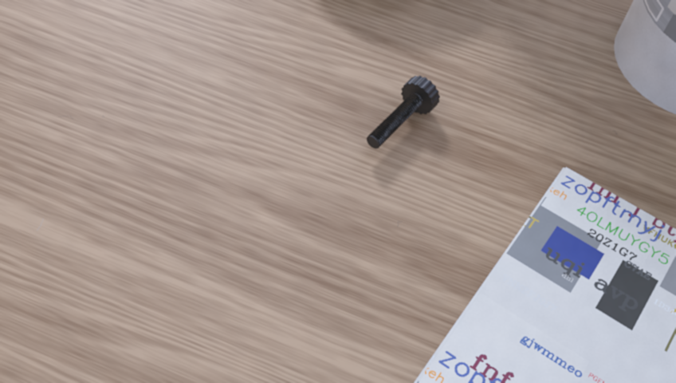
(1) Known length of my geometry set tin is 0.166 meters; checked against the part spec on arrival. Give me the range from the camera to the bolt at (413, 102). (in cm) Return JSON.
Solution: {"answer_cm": 40.2}
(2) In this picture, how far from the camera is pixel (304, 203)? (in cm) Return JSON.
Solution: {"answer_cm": 37.6}
